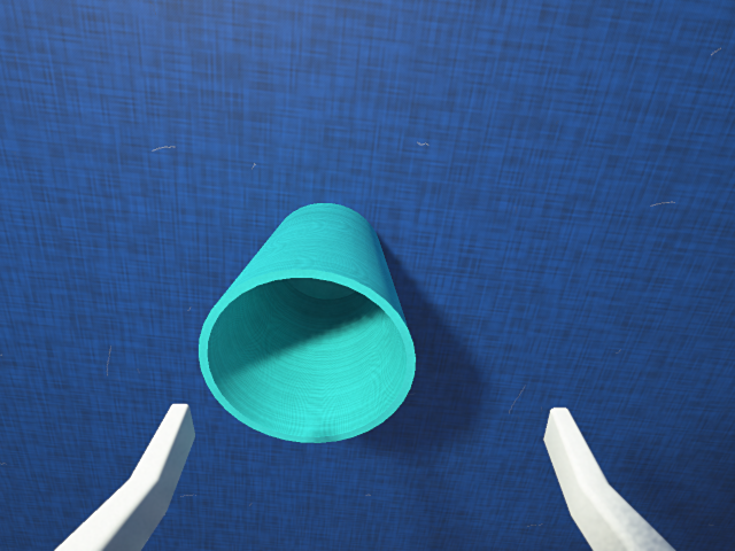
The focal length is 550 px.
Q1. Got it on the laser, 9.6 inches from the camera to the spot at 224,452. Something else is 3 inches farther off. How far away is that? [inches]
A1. 12.6 inches.

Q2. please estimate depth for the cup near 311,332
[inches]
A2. 7.3 inches.

